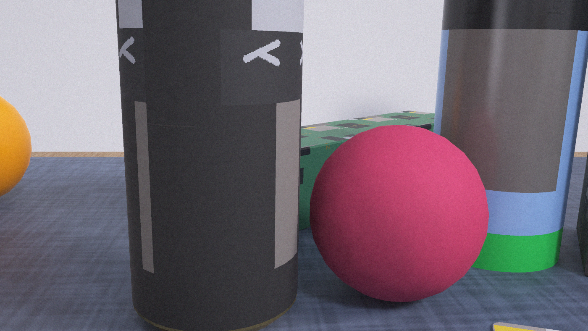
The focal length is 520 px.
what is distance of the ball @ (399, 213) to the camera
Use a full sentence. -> The depth of the ball @ (399, 213) is 0.147 m.
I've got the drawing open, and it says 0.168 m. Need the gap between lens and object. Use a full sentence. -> The ball @ (399, 213) is at a depth of 0.168 m.
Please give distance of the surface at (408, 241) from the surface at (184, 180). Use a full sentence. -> Measured point to point, the surface at (408, 241) and the surface at (184, 180) are 0.074 m apart.
